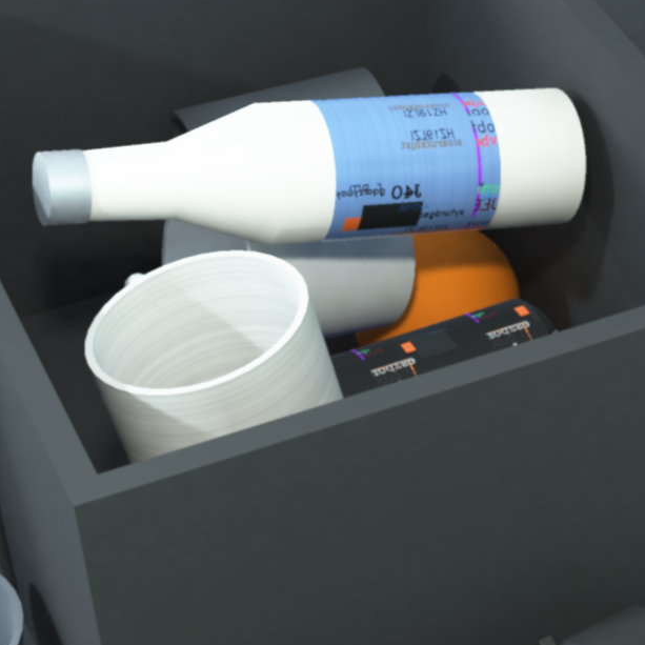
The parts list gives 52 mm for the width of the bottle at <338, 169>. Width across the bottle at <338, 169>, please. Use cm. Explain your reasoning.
Real size = 5.2 cm, as given
There's nothing to calculate: the width is 5.2 cm.
